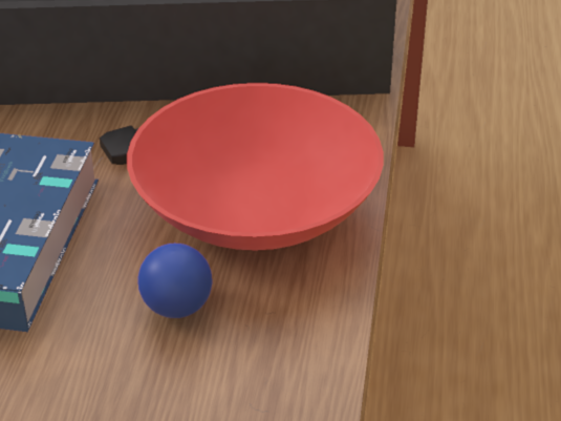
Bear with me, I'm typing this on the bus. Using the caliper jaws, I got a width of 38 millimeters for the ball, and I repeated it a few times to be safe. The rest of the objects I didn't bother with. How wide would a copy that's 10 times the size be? 380 millimeters
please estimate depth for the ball 586 millimeters
